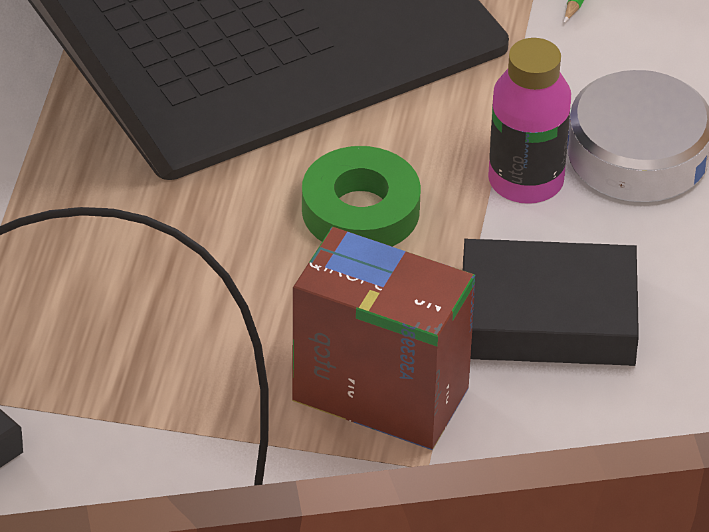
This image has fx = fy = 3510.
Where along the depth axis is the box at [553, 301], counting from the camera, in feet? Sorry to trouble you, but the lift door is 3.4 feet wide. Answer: 6.5
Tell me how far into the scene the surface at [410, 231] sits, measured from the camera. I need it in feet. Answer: 6.7
